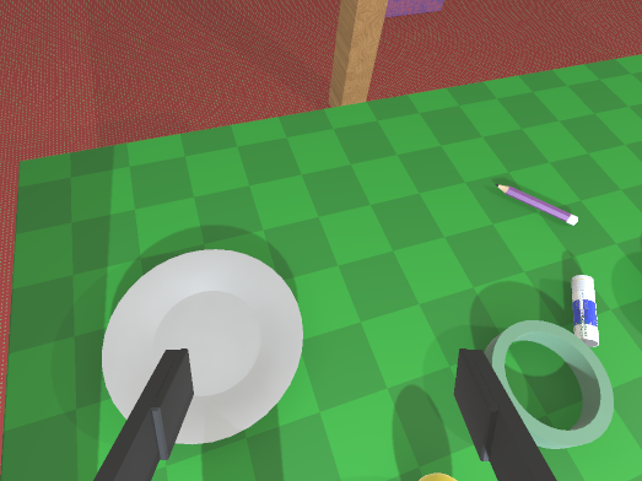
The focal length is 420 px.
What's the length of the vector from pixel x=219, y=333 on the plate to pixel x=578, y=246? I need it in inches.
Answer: Approximately 15 in
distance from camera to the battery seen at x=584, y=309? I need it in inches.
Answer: Approximately 15 in
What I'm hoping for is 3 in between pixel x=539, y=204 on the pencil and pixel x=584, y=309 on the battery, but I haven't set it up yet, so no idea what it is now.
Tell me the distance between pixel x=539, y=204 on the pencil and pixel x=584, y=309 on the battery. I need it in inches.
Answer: Approximately 5 in
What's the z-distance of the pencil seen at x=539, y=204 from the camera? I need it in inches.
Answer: Approximately 18 in
